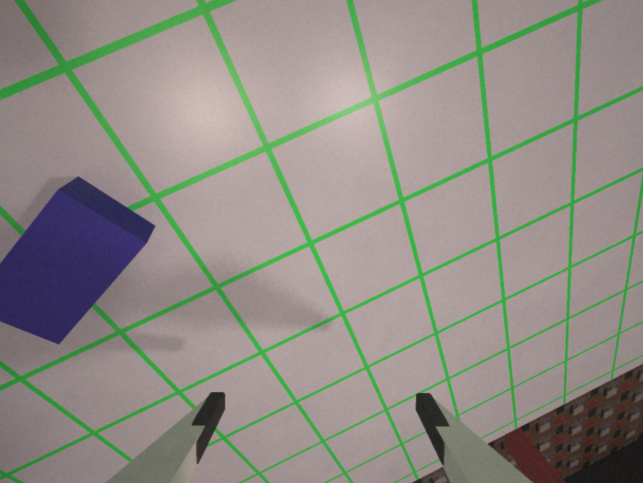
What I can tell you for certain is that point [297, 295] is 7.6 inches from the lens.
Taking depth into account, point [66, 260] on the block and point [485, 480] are 6.7 inches apart.
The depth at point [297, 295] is 7.6 inches.
